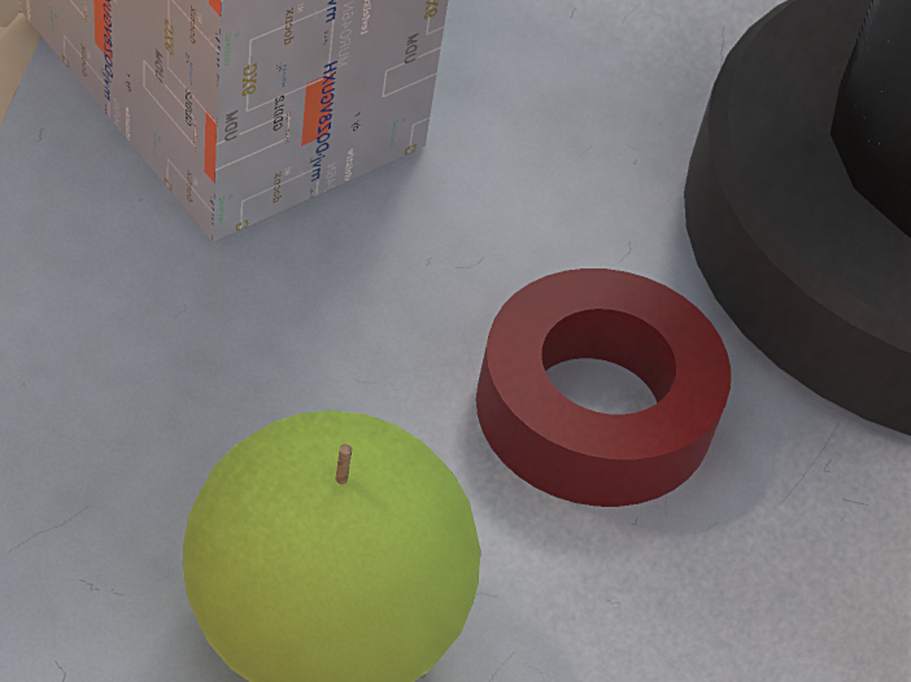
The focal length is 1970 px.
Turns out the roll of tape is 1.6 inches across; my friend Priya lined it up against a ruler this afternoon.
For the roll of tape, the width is 1.6 inches.
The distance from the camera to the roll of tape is 13.6 inches.
